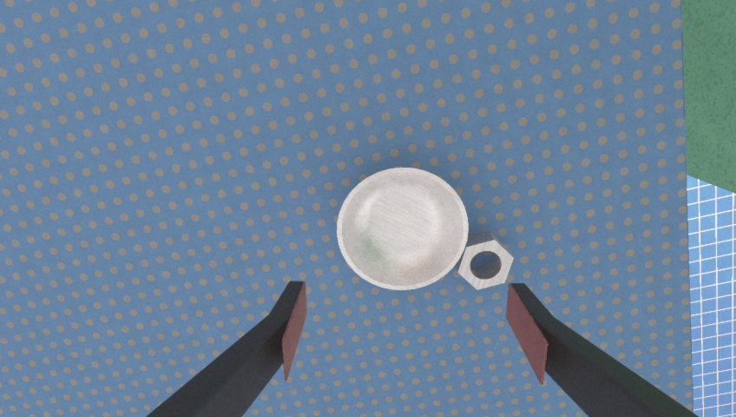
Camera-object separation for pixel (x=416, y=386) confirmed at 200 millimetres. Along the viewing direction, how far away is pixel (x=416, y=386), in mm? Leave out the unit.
200

